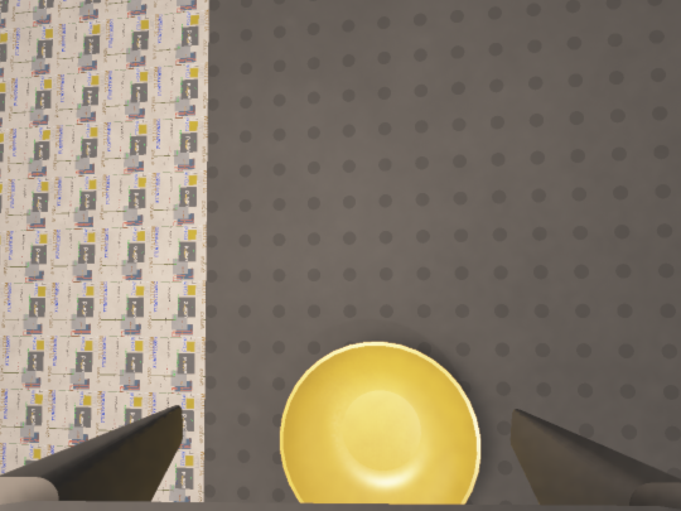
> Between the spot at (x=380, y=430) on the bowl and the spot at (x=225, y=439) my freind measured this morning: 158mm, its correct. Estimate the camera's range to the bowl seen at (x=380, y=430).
435mm
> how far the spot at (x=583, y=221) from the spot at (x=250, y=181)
326mm
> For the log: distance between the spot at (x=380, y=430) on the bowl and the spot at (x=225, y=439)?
158mm
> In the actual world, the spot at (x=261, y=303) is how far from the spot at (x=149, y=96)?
1158mm
